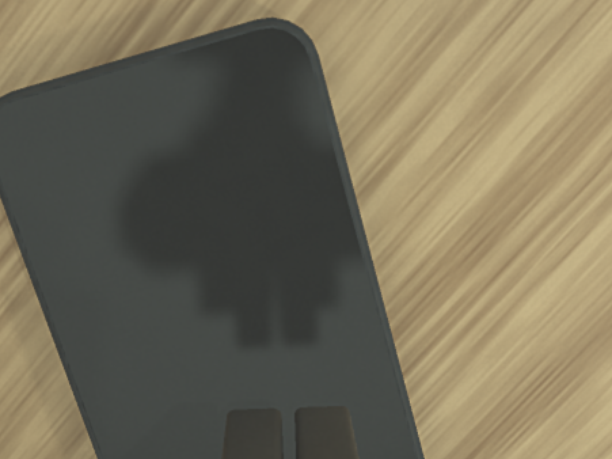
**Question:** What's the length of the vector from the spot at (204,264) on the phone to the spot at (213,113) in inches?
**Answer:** around 1.2 in

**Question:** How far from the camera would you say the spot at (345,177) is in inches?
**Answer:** around 6.7 in

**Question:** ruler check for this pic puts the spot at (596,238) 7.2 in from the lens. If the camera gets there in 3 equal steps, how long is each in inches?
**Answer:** 2.4 in

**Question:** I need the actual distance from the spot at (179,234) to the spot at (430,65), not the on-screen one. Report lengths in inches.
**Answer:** around 2.4 in

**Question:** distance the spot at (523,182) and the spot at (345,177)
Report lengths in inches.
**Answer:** around 1.6 in

